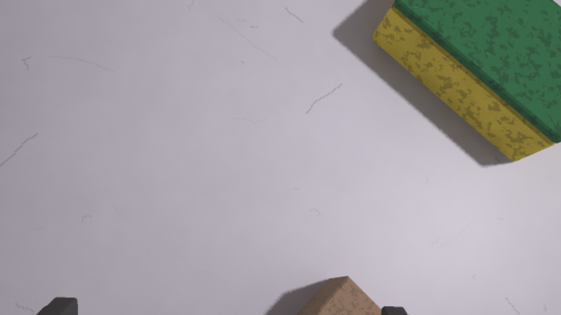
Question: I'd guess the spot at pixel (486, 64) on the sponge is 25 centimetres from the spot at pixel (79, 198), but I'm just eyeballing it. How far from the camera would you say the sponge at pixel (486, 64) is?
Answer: Approximately 21.7 centimetres.

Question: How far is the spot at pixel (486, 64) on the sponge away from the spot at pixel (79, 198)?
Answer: Approximately 20.8 centimetres.

